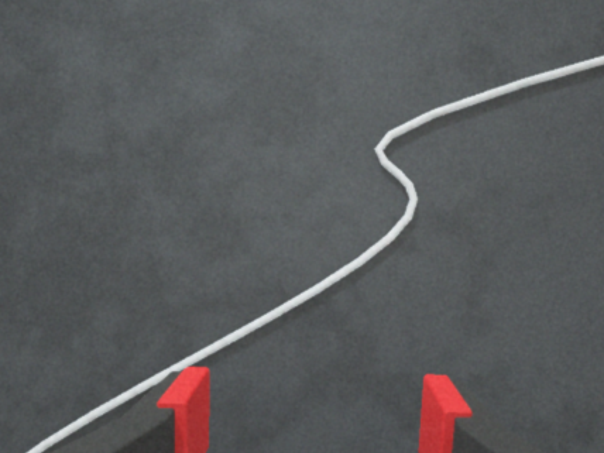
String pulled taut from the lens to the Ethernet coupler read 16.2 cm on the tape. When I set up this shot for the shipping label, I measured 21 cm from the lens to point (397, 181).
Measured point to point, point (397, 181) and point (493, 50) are 8.8 cm apart.
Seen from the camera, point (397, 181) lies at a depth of 21 cm.
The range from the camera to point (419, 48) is 21.9 cm.
